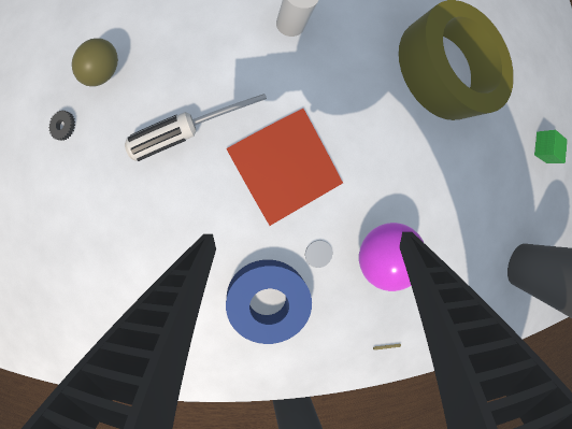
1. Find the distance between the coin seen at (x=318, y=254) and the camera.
About 25.5 cm.
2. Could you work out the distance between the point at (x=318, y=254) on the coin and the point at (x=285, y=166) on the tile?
About 7.9 cm.
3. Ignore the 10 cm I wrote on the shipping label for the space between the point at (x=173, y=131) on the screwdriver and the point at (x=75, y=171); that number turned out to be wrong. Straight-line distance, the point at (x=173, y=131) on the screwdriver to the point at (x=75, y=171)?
About 10.1 cm.
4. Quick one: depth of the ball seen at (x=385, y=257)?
About 21.3 cm.
